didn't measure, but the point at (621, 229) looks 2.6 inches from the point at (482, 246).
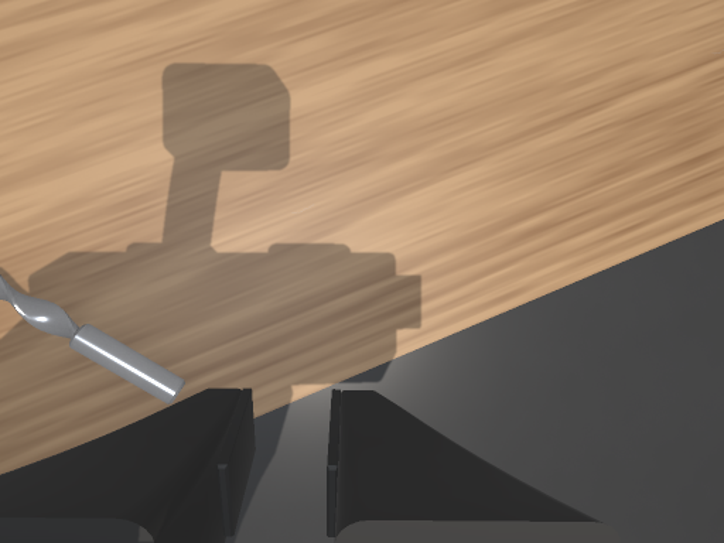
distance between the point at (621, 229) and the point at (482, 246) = 2.9 inches
